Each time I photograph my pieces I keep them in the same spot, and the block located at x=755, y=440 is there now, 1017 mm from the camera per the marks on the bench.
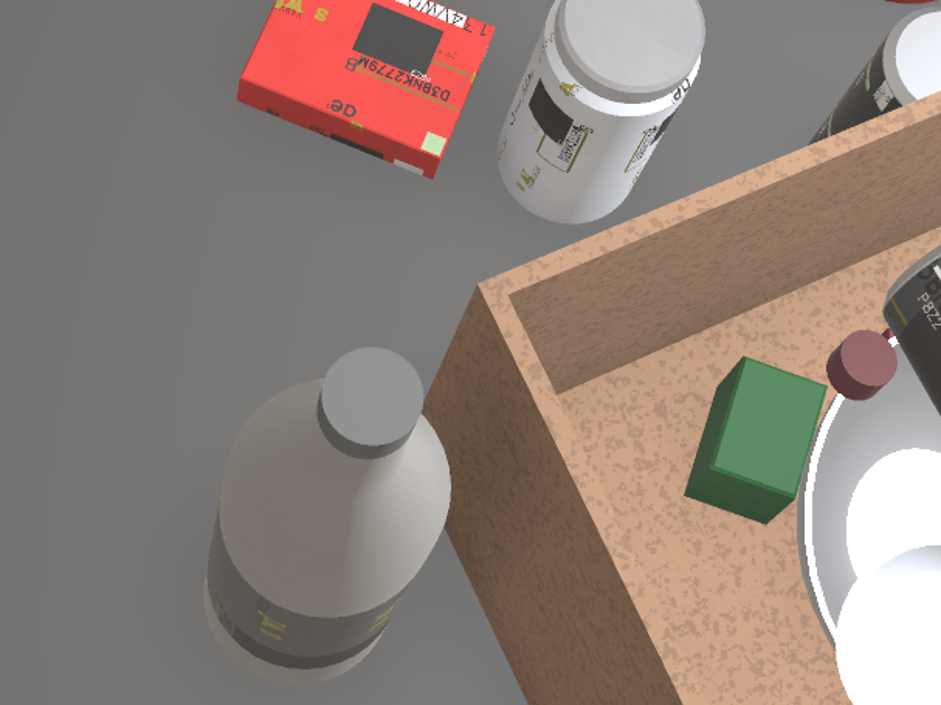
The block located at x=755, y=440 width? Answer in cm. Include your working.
Distance from the camera = 101.7 cm (your figure)
Endpoints: (706, 425), (807, 456)
Size in pixels = sqrt((807 - 706)**2 + (456 - 425)**2) = 106 px
Focal length ~ 2460 px
Actual size = distance from the camera * size in pixels / focal length = 101.7 * 106 / 2460 = 4.4 cm
